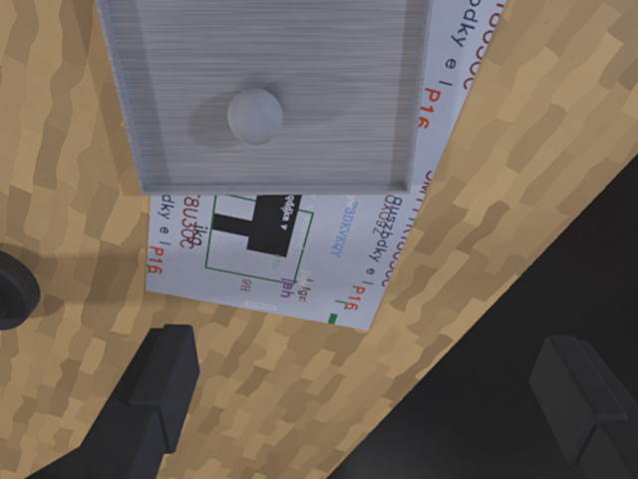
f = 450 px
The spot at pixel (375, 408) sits 54.6 centimeters from the camera.
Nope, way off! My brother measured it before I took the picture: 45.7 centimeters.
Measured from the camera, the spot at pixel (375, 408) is 45.7 centimeters away.
